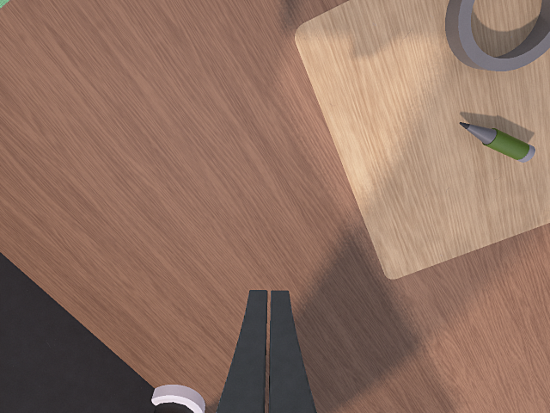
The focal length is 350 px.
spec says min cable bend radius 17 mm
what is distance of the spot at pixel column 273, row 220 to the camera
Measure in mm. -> 400
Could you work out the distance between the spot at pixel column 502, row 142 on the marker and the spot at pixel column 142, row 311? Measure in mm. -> 457
